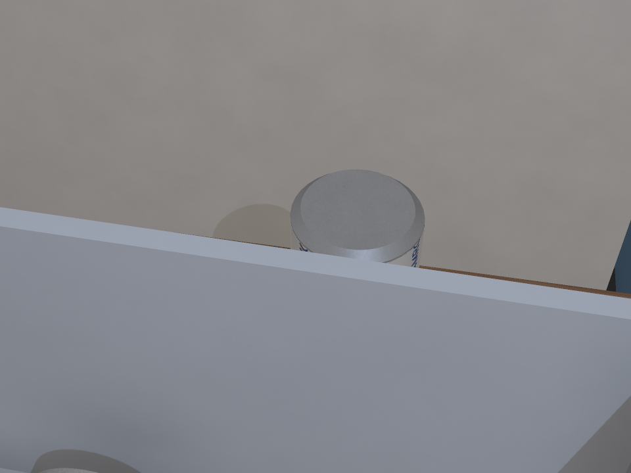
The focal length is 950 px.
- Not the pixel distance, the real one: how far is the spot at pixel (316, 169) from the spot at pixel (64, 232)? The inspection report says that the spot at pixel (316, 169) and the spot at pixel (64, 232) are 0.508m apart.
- 0.508m
